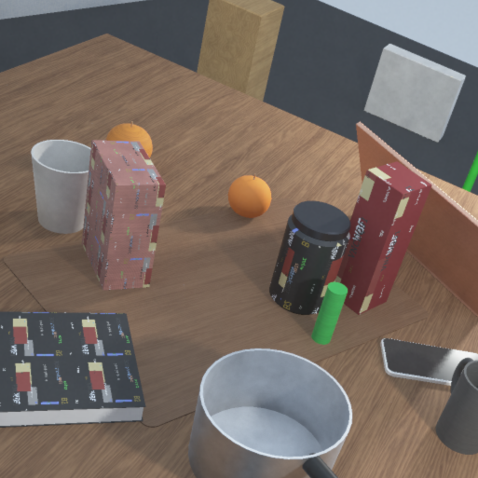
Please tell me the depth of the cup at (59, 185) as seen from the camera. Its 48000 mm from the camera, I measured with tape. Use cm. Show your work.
48000 mm can't be right, so I'll go by the picture.
True size ≈ 7.1 cm
Edges: (34, 186), (87, 186)
Size in pixels = 87 - 34 = 53 px
Focal length ≈ 810 px
Depth = focal length · true size / size in pixels = 810 · 7.1 / 53 = 108.5 cm
